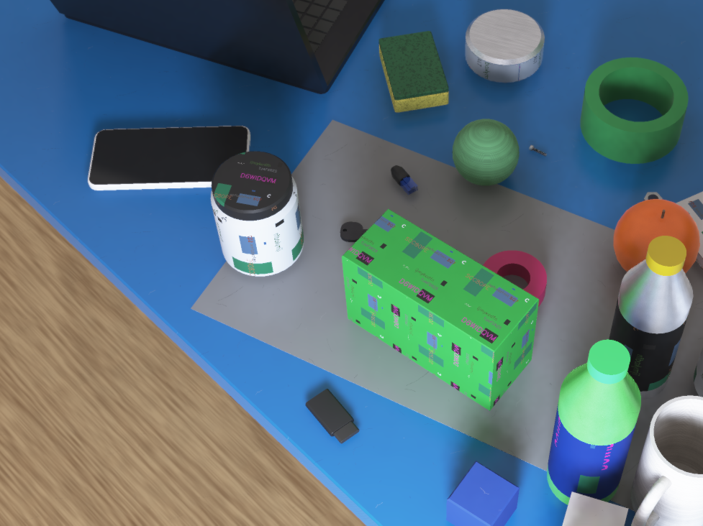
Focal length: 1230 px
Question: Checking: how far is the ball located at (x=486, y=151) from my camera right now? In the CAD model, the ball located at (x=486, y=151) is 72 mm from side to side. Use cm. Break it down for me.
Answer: Actual size ≈ 7.2 cm (your figure)
Edges: (462, 175), (509, 128)
Size in the image = √((509 − 462)² + (175 − 128)²) = 66 px
Depth = focal length × actual size ÷ size in the image = 1230 × 7.2 ÷ 66 = 134.2 cm
